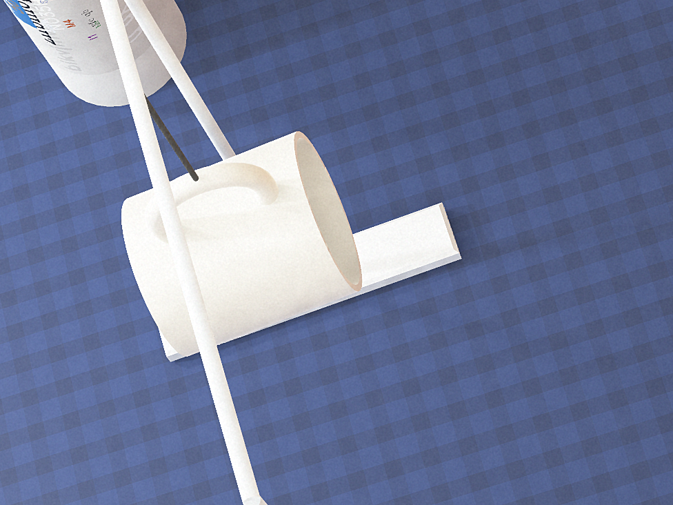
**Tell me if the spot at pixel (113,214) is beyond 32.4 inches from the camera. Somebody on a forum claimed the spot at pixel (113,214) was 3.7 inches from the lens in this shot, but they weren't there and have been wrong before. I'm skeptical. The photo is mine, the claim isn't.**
Yes

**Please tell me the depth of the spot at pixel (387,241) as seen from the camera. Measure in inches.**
Approximately 50.2 inches

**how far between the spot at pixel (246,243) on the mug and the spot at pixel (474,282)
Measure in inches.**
Approximately 10.7 inches

